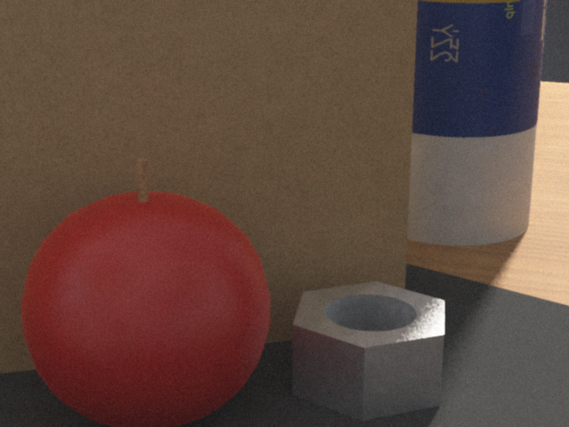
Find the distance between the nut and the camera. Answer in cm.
28.4
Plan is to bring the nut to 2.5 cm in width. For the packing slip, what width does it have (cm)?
3.8
